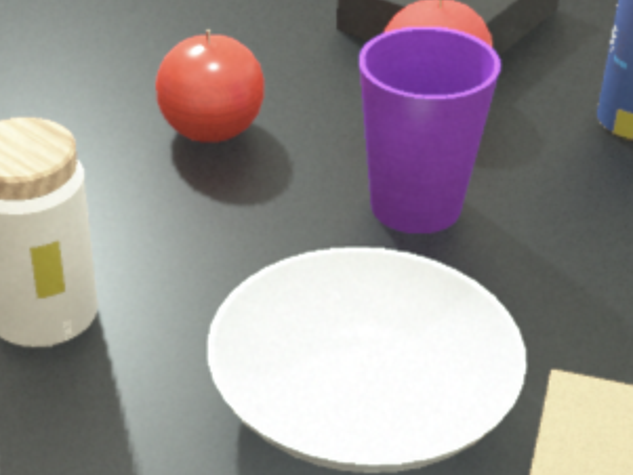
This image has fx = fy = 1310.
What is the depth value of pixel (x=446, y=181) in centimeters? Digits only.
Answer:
78.6
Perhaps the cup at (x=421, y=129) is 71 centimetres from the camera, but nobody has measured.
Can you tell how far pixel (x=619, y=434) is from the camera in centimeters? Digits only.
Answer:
62.8
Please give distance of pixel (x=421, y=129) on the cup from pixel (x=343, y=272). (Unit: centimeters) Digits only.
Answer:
9.3
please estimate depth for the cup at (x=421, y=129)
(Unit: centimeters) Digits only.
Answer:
75.5
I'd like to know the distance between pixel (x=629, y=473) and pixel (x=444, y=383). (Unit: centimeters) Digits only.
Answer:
12.5
